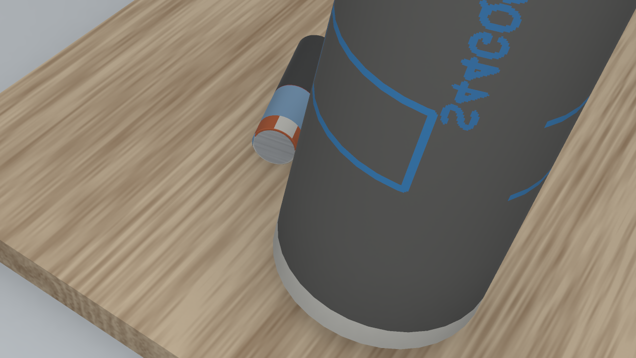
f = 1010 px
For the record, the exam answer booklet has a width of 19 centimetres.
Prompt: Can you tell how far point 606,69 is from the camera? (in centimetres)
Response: 37.8

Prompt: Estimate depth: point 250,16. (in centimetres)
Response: 35.7

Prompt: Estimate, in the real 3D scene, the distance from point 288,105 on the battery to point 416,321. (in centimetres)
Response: 8.5

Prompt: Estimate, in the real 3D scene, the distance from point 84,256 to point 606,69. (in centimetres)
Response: 21

